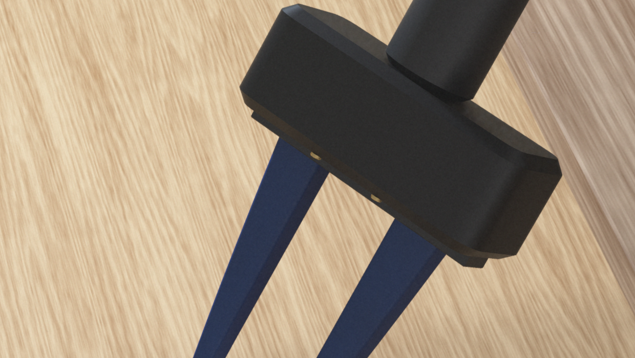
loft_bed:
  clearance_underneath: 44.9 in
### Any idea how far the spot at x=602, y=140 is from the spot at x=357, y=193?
As the crow flies, the spot at x=602, y=140 to the spot at x=357, y=193 is 37.1 in.

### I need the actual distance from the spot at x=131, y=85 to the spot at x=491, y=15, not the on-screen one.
In the real scene, the spot at x=131, y=85 and the spot at x=491, y=15 are separated by 62.9 in, point to point.

